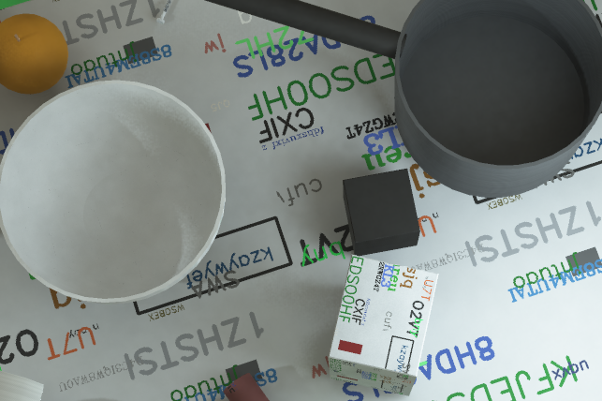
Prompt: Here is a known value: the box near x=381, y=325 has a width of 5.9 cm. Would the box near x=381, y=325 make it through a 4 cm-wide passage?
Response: no

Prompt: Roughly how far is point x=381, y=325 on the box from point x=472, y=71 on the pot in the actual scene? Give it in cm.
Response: 25.3

